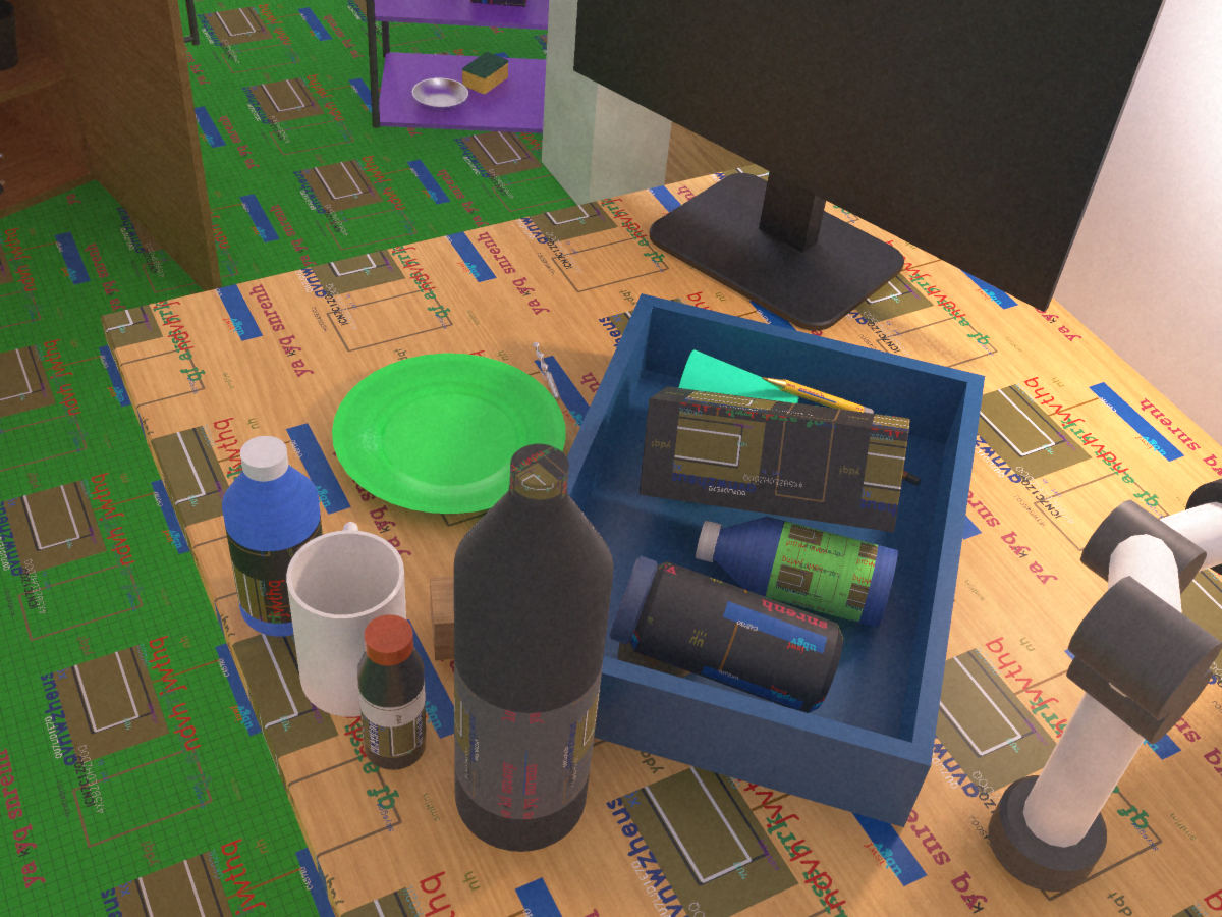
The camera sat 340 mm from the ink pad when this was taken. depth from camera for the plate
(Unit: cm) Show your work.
Actual size: about 19.1 cm
Edge pixels: (332, 433), (564, 433)
Apparent size = 564 - 332 = 232 px
Focal length: about 1370 px
Distance = focal length * actual size / apparent size = 1370 * 19.1 / 232 = 112.8 cm
